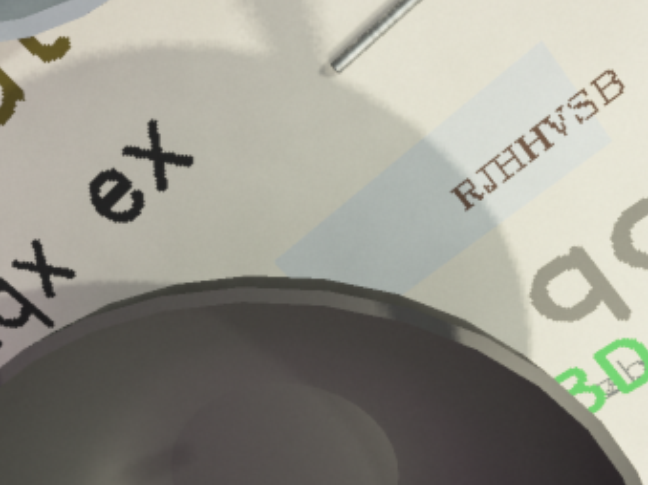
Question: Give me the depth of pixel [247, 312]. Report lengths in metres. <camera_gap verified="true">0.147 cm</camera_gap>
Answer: About 0.147 meters, going by the photo. Is 0.147 cm a typo?

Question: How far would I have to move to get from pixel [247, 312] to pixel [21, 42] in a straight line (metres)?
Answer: 0.083 meters

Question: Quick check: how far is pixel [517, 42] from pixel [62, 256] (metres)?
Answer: 0.125 meters

